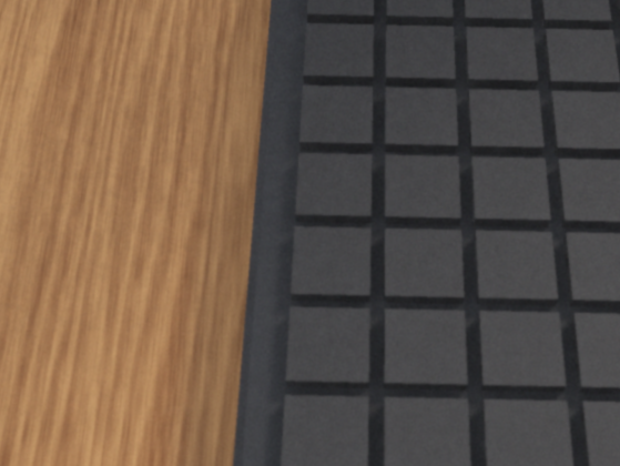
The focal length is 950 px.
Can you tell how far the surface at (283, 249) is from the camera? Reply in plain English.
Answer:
20.2 cm from the camera.
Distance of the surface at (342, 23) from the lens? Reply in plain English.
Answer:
Approximately 23.5 cm.
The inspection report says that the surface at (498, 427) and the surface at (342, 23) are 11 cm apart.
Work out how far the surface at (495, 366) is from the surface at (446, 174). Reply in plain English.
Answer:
It comes to 4.7 cm.
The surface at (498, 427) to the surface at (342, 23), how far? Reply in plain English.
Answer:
That's given as 11 cm.
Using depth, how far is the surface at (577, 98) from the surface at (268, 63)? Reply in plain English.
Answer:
It comes to 7.3 cm.
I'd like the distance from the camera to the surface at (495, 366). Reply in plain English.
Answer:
The camera is 18.5 cm from the surface at (495, 366).
